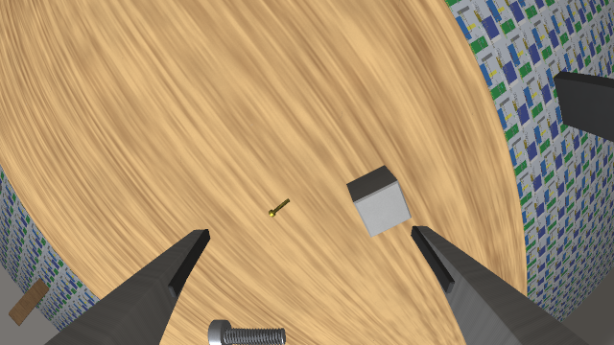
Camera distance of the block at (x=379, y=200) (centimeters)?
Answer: 16.1 centimetres
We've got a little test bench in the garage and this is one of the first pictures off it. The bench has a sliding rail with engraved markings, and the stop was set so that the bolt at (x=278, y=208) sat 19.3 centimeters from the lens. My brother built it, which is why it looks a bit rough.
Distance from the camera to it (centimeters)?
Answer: 19.3 centimetres
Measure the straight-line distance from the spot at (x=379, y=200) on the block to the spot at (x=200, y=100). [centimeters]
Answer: 14 centimetres
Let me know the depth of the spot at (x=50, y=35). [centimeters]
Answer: 13.4 centimetres
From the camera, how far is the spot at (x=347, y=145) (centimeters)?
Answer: 18 centimetres
